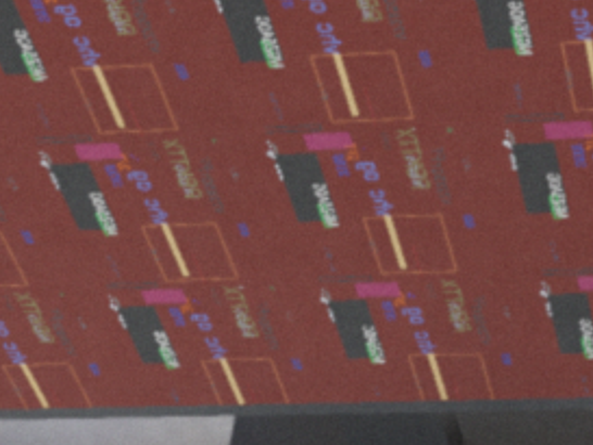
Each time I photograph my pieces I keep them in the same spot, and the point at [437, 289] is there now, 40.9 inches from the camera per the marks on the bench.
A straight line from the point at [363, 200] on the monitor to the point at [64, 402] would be 9.9 inches long.
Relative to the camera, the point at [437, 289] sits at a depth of 40.9 inches.
